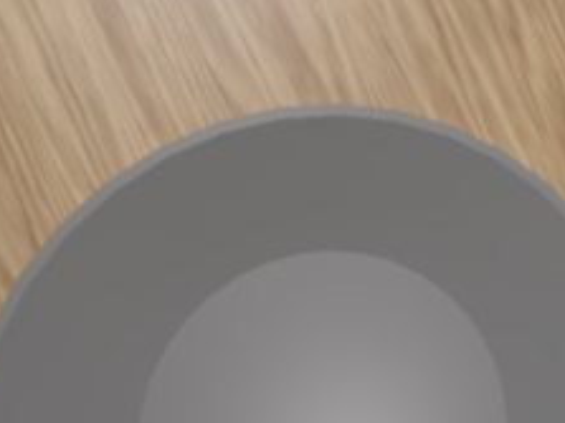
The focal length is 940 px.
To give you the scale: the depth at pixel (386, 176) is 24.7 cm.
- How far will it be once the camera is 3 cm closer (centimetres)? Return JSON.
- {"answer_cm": 21.7}
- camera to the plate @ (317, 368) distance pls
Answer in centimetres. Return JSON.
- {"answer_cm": 25.6}
